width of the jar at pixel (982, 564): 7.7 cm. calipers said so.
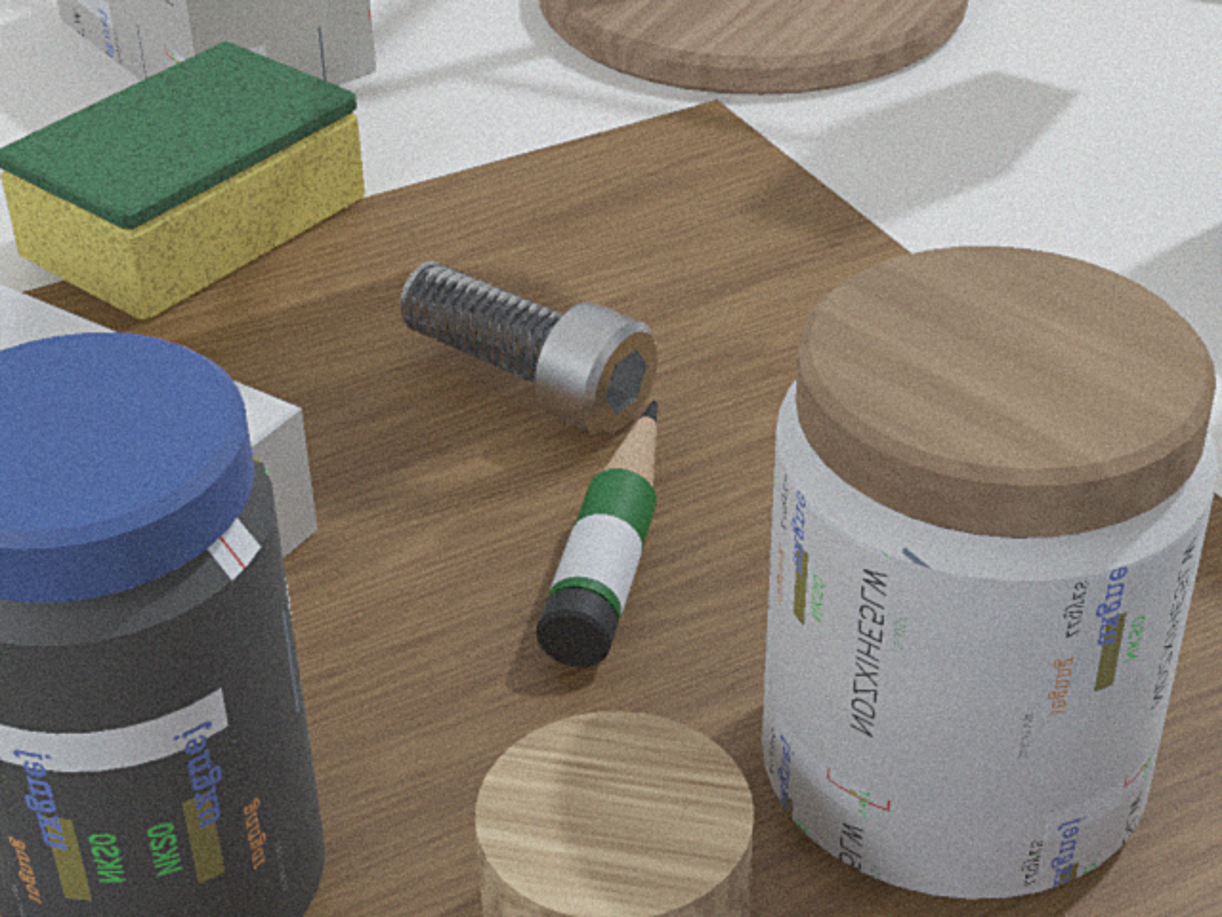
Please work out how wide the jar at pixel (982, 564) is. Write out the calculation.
Physical size = 7.7 cm (from the question)
Answer: 7.7 cm
